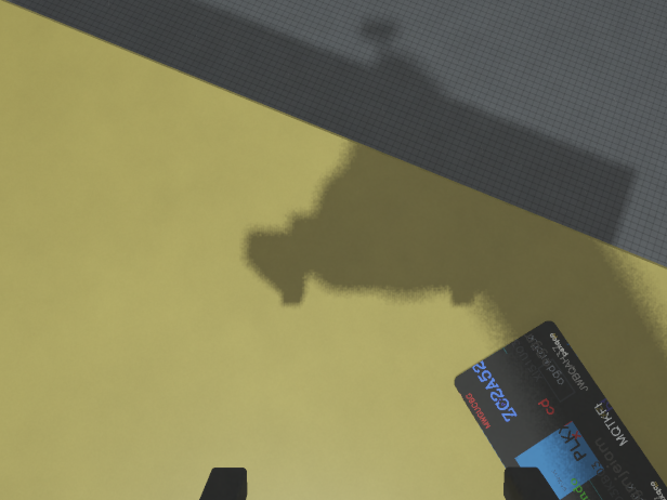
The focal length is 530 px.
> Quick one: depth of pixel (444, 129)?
Around 117.2 cm.
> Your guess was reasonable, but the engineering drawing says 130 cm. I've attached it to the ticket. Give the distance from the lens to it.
130 cm.
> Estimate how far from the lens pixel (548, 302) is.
That's 26.7 cm.
